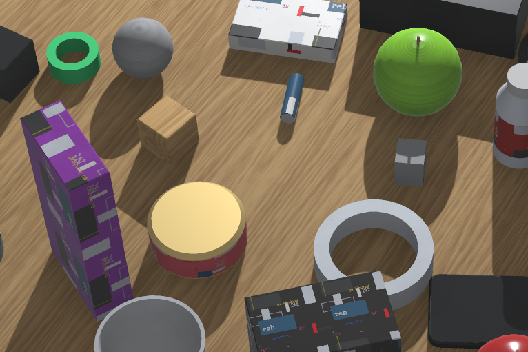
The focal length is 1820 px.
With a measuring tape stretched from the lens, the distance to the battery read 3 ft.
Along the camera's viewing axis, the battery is 3 ft out.
